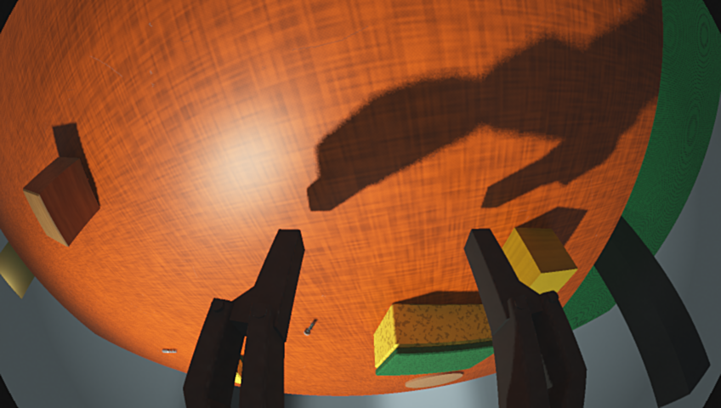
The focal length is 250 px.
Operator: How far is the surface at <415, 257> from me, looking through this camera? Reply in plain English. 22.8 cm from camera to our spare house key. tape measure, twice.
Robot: It's about 13.4 cm away.
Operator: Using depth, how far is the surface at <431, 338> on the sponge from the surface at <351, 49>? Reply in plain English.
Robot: Just about 16.5 cm.
